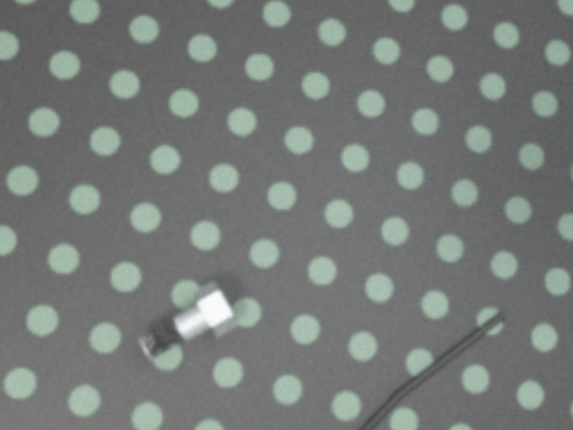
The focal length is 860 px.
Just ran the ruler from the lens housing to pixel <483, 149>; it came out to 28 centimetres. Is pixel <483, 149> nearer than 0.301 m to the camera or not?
yes
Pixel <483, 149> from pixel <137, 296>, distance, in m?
0.12
